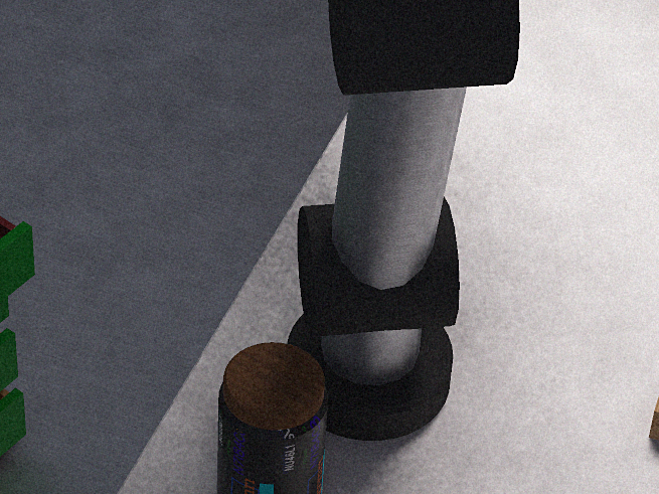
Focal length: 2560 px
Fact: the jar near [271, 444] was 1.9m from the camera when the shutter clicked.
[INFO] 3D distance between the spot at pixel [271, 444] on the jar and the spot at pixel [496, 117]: 0.56m.
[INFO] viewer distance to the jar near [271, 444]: 1.9m.
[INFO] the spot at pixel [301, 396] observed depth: 1.9m.
